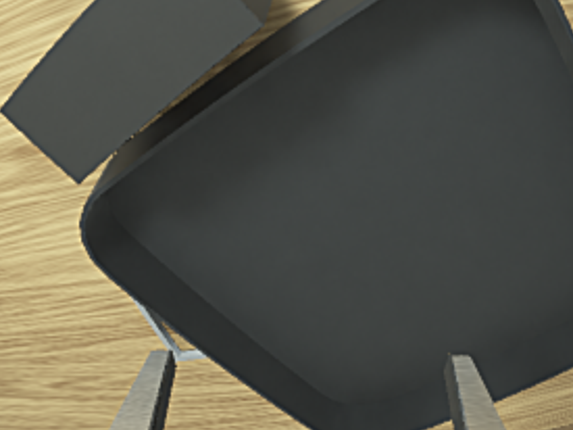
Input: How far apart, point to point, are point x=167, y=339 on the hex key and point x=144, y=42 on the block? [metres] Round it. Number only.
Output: 0.22
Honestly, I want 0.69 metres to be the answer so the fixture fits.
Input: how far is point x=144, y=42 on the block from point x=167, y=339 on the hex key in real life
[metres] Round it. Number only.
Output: 0.22
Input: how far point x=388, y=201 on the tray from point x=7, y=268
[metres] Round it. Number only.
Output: 0.23
